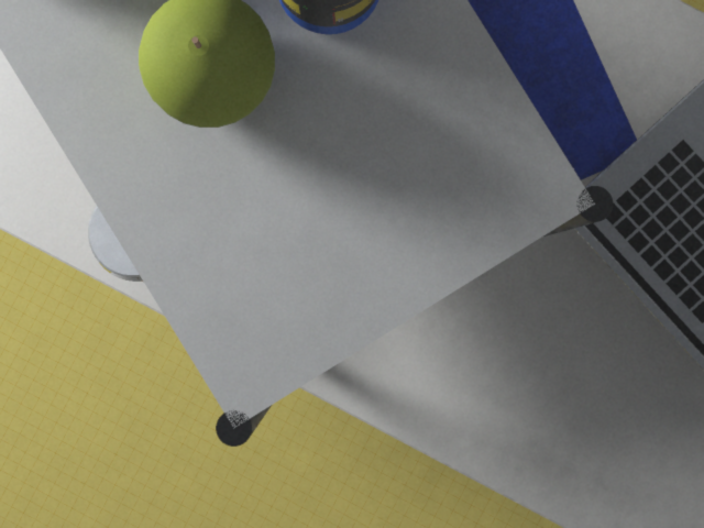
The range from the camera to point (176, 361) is 1.862 meters.
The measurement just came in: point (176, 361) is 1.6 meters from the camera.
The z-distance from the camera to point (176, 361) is 1.6 meters.
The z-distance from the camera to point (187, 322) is 0.428 meters.
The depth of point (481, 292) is 0.935 meters.
